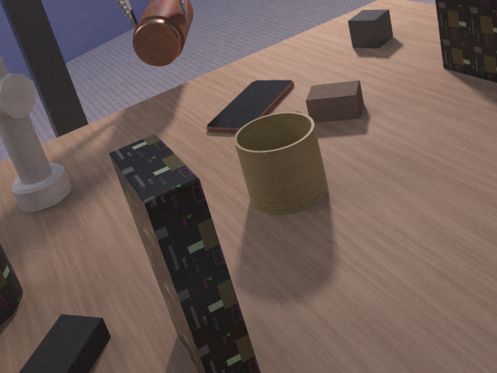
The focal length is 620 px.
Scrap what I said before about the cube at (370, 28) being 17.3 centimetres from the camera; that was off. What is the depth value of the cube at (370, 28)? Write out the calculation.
Physical size ≈ 6.2 cm
Edge pixels: (350, 32), (390, 26)
Size in the image = √((390 - 350)² + (32 - 26)²) = 40 px
Depth = focal length × physical size / size in the image = 620 × 6.2 / 40 = 96.1 cm
